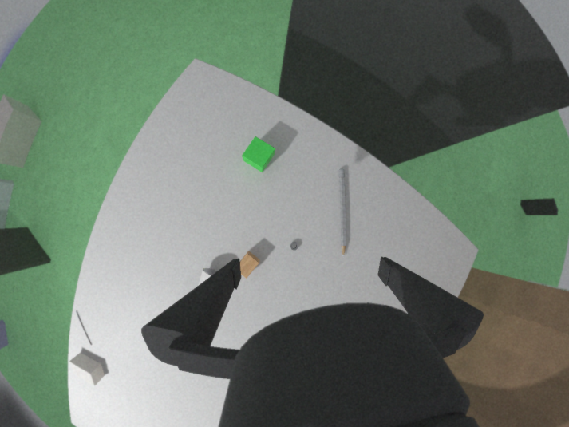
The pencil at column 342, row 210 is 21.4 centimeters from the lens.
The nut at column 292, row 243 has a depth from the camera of 21.1 centimeters.
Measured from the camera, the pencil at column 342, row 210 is 21.4 centimeters away.
